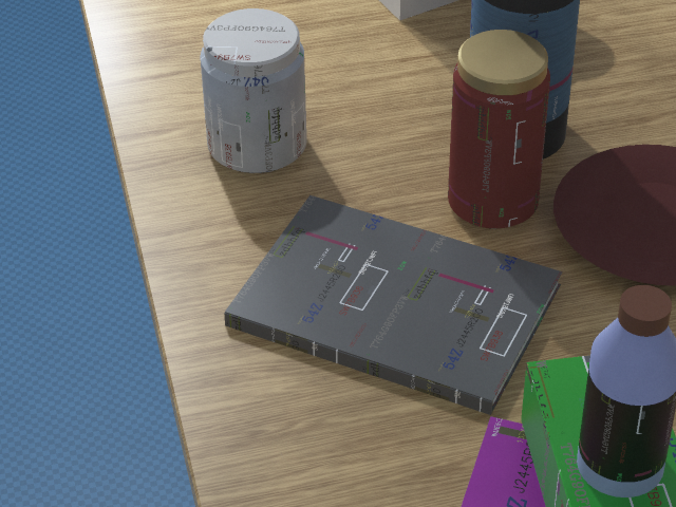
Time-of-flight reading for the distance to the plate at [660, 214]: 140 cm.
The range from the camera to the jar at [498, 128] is 131.6 cm.
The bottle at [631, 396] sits 100.7 cm from the camera.
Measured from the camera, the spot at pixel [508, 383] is 126.9 cm away.
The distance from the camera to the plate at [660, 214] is 140 cm.
